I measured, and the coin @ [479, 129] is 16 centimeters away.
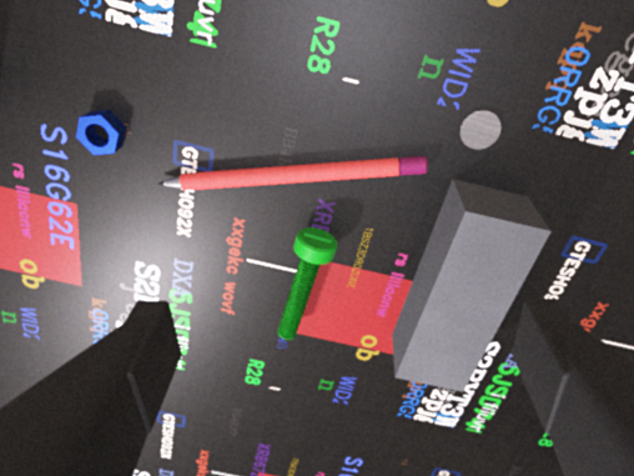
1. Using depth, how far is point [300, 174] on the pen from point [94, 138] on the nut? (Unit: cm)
About 7.6 centimeters
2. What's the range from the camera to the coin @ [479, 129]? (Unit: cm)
16 centimeters
